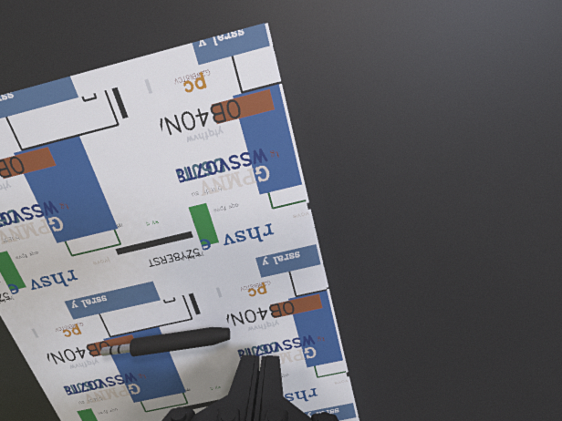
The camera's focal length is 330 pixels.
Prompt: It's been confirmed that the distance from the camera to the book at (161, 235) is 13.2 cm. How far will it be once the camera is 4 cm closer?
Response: 9.2 cm

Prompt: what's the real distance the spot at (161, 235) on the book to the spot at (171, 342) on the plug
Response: 4.5 cm

